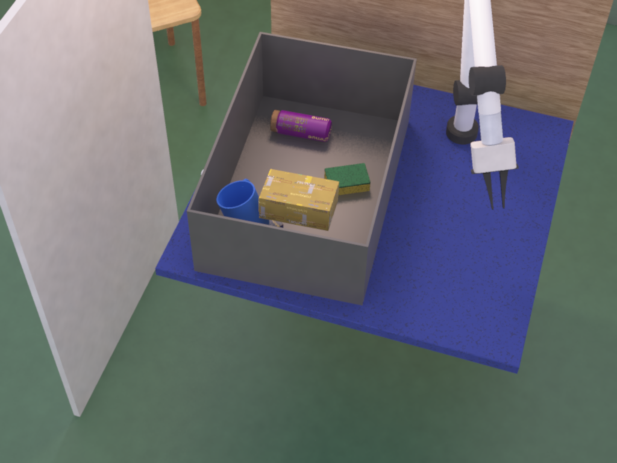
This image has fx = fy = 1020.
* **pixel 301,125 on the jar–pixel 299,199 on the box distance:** 0.4 m
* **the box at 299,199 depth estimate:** 2.25 m
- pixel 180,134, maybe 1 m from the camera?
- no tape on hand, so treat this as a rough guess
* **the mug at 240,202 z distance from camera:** 2.36 m
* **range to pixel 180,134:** 3.91 m
